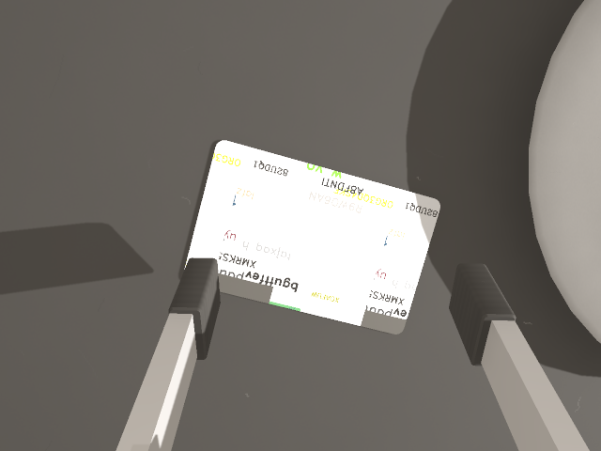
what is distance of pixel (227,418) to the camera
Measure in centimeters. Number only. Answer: 18.9
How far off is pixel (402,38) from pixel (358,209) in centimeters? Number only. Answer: 6.4
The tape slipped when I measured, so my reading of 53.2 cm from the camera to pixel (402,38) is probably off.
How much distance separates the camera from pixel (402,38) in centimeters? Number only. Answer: 17.7
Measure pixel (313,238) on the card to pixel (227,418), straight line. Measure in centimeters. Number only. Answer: 7.7
